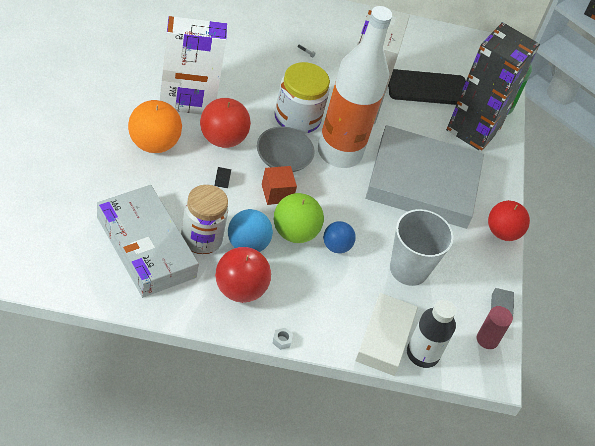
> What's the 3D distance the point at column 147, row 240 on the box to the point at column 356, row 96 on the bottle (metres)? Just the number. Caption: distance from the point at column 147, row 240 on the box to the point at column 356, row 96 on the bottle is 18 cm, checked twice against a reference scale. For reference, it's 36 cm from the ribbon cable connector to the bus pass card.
0.18
